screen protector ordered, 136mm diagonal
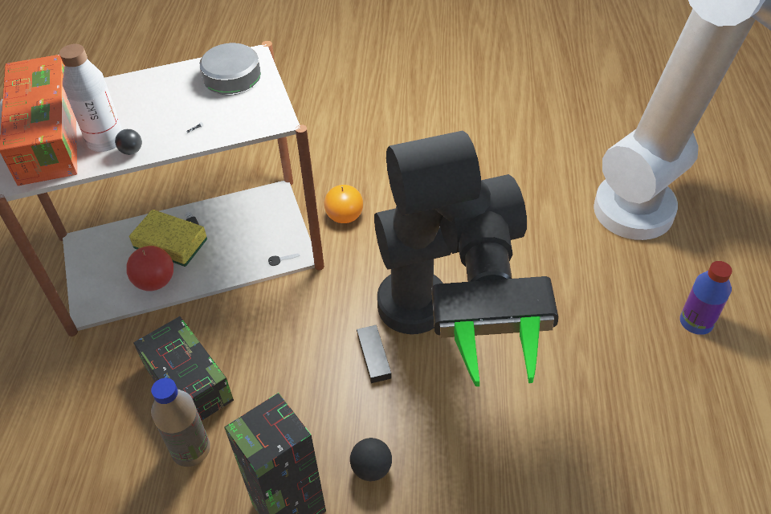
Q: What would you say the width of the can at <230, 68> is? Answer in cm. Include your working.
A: Depth ≈ 114.0 cm
Opposite edges: (202, 74), (258, 63)
Apparent span = √((258 - 202)² + (74 - 63)²) = 57 px
Focal length ≈ 800 px
Real span = depth × apparent span / focal length = 114.0 × 57 / 800 = 8.1 cm
